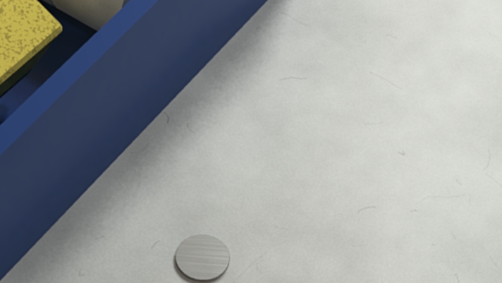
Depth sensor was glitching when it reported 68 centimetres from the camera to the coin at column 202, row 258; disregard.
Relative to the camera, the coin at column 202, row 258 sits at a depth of 53.1 centimetres.
